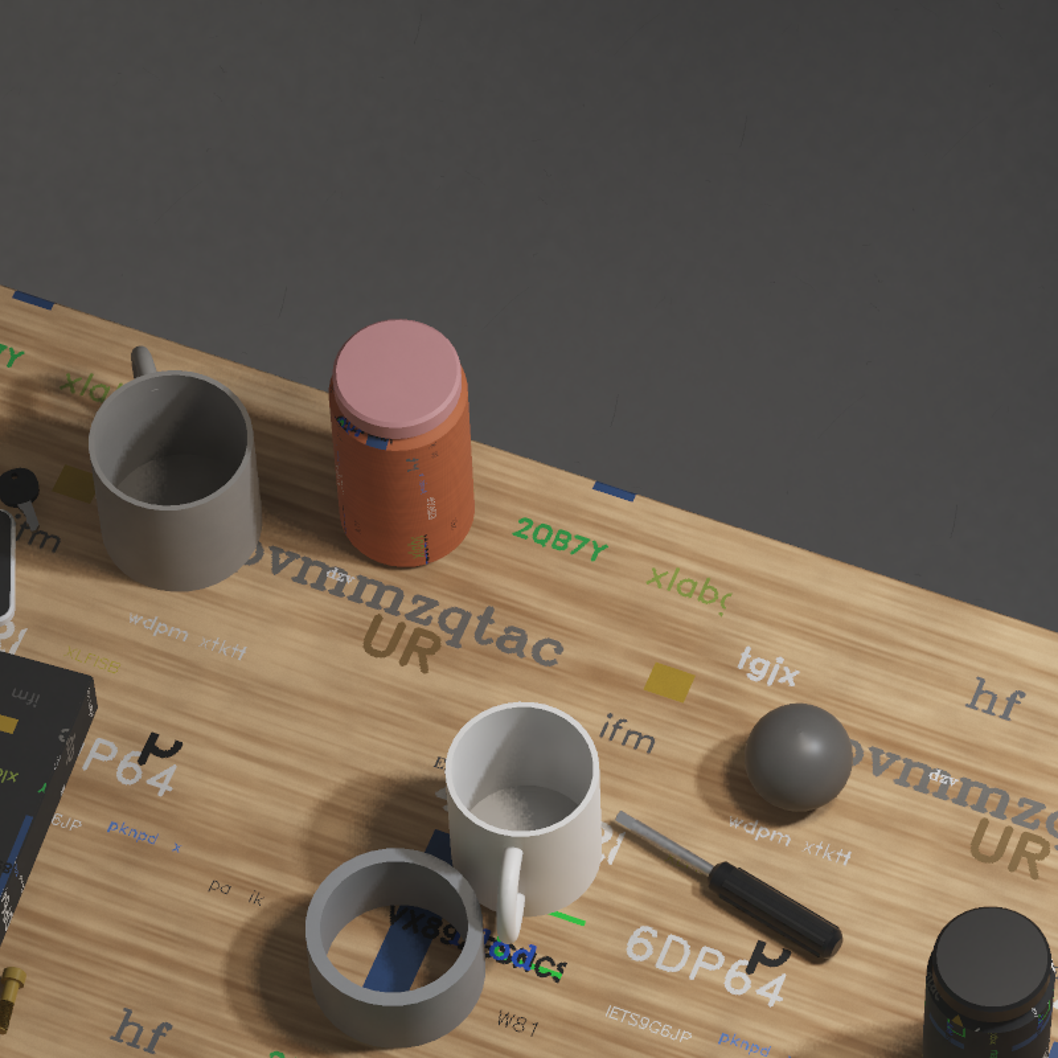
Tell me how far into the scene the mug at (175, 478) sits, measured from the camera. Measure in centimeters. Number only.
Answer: 371
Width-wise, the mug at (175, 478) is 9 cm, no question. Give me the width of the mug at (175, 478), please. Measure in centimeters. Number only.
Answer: 9
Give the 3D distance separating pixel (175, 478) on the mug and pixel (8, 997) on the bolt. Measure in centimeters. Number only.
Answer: 34
